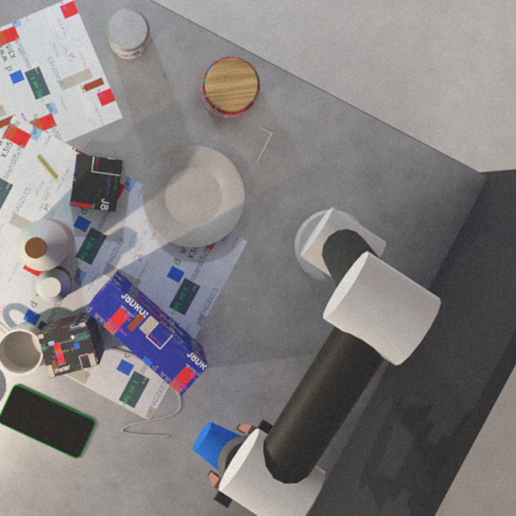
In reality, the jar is 0.09 m wide.
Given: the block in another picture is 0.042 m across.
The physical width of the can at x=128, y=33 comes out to 0.06 m.
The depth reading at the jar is 2.16 m.
